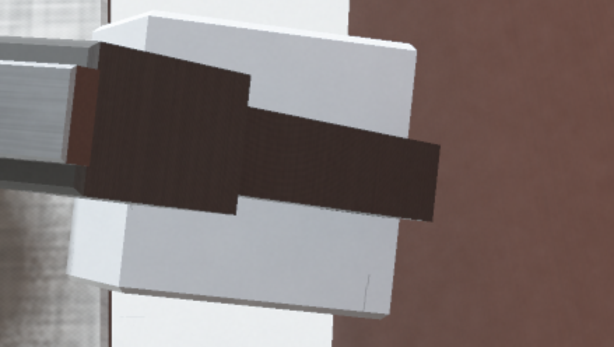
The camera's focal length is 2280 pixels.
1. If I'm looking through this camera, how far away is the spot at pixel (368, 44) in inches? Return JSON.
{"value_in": 15.9}
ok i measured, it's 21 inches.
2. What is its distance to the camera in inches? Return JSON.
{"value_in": 21}
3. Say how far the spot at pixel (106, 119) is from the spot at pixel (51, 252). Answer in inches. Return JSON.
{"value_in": 16.1}
